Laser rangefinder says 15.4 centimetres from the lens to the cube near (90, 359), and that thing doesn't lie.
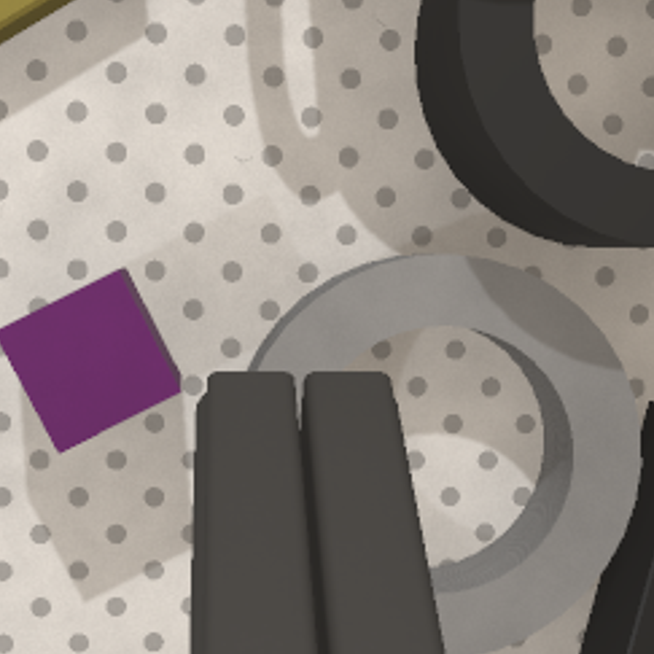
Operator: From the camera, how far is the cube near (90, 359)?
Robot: 15.4 centimetres
